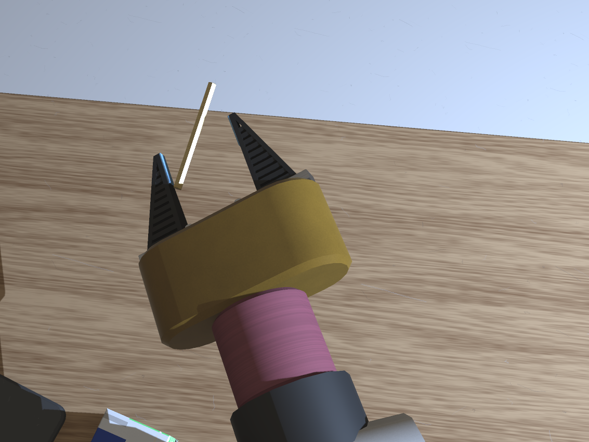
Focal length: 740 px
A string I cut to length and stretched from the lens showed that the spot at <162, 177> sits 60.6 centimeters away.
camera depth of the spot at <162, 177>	60.6 centimeters
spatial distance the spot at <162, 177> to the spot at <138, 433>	23 centimeters
